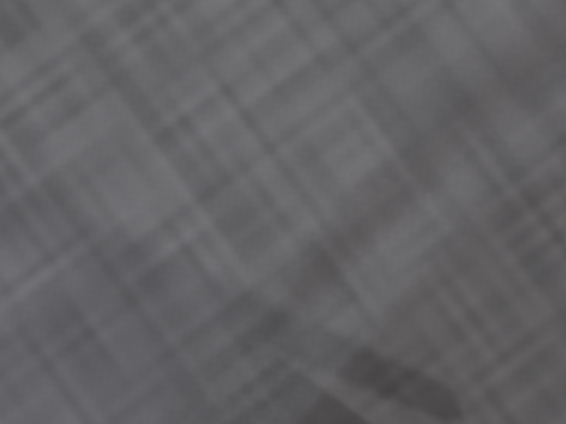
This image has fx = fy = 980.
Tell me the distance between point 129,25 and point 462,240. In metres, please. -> 0.082
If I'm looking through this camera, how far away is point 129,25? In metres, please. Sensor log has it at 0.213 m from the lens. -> 0.213
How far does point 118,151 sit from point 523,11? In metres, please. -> 0.093
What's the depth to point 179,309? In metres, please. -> 0.213
